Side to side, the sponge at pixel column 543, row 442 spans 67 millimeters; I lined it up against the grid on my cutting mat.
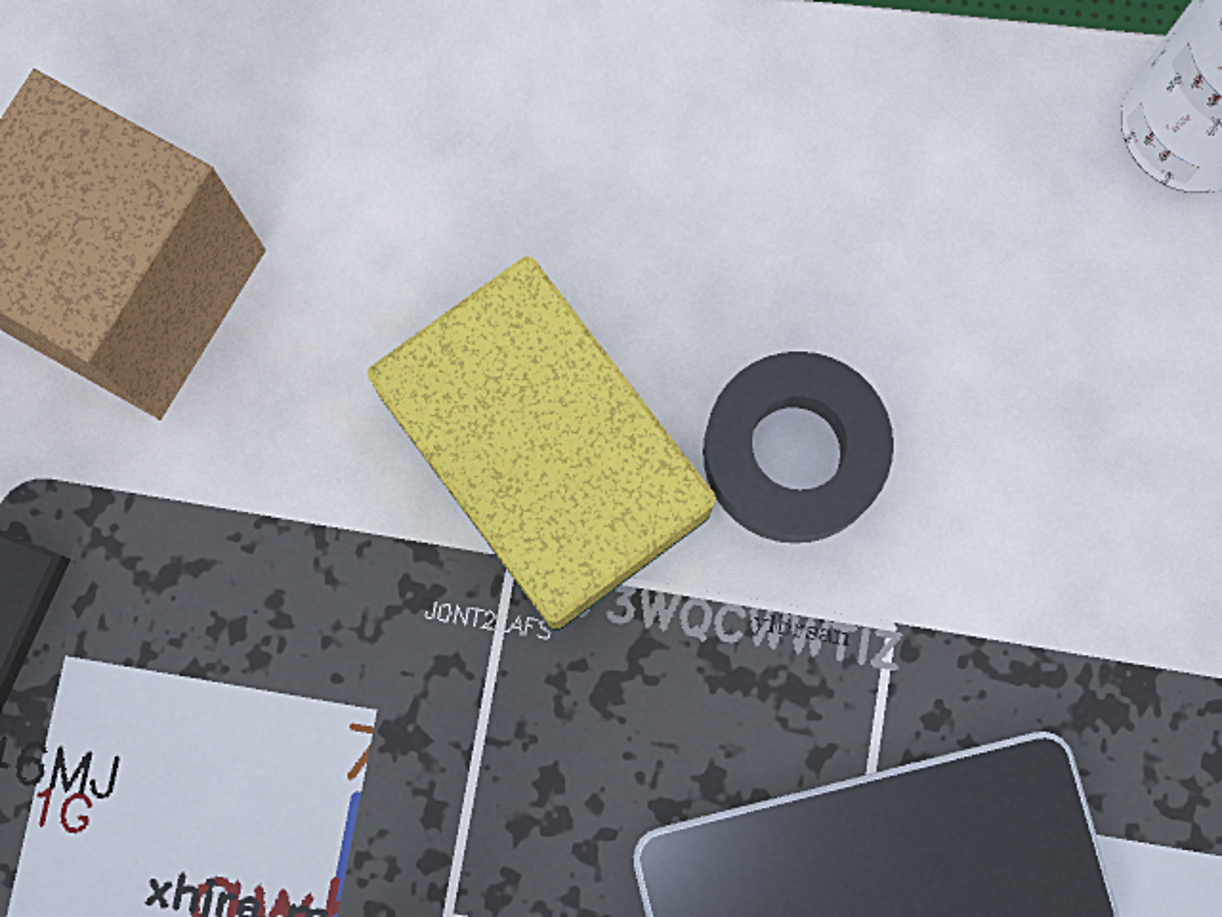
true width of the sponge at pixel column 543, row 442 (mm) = 67
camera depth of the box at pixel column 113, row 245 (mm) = 534
